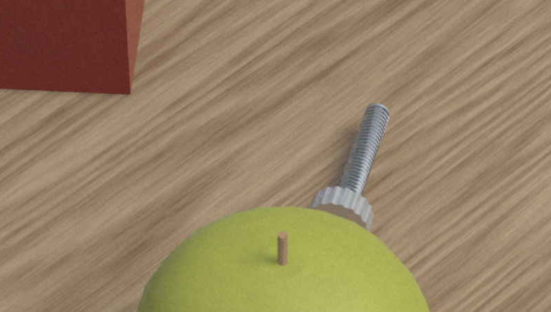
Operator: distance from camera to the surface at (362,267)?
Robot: 63.8 centimetres
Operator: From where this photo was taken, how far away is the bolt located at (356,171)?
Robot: 74.3 centimetres
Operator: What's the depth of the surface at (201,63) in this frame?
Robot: 79.7 centimetres
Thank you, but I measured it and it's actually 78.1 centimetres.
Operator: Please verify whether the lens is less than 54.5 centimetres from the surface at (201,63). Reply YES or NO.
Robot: NO
